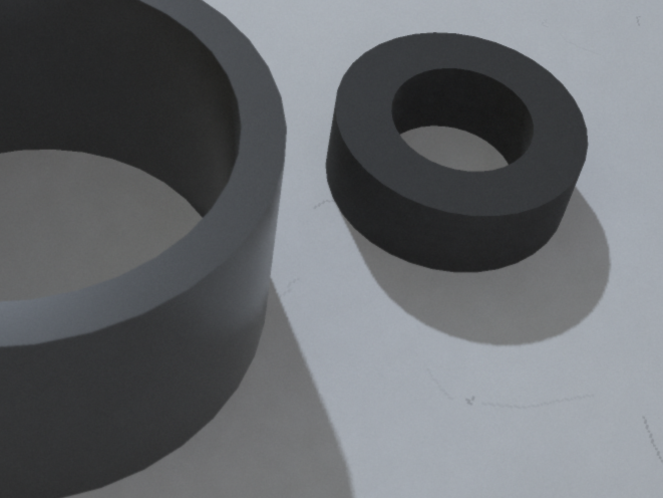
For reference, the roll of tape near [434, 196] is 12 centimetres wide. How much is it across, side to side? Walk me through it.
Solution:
Actual span ≈ 12.0 cm, as given
Answer: 12.0 cm
